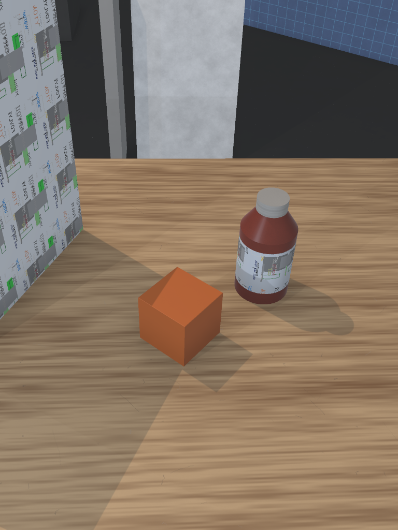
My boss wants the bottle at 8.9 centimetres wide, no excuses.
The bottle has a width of 5.4 centimetres.
